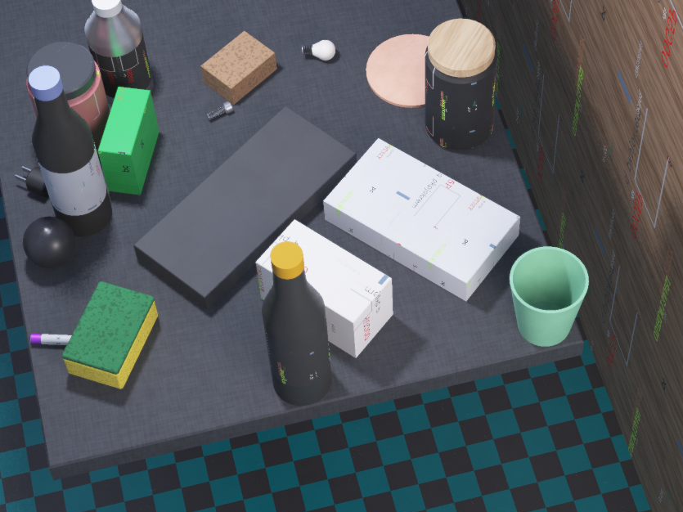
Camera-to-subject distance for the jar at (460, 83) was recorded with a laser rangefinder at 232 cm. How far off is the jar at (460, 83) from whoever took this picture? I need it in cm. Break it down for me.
Depth ~ 232.0 cm (from the question)
Answer: 232.0 cm
